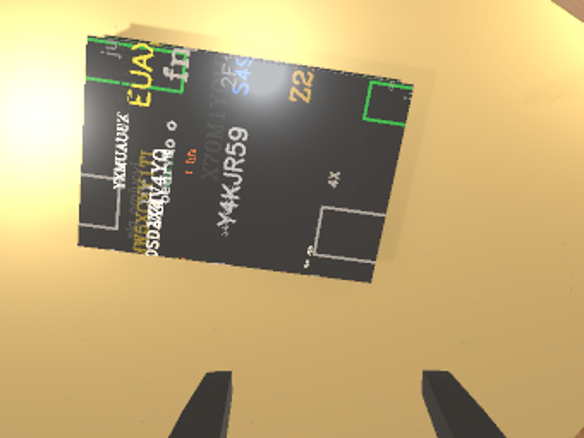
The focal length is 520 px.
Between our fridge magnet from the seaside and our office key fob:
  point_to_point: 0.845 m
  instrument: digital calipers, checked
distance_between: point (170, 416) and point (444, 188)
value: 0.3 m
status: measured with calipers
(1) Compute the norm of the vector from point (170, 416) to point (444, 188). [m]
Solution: 0.3 m
